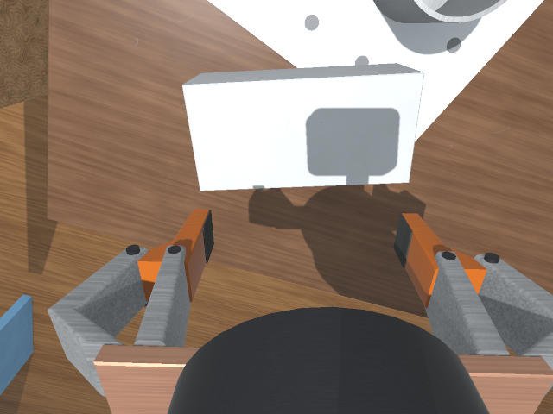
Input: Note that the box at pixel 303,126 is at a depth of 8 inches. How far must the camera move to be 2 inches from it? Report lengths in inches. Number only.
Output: 6
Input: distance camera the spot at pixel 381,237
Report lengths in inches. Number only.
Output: 12
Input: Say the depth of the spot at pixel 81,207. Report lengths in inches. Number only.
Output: 12
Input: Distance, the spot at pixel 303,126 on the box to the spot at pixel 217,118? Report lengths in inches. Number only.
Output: 2
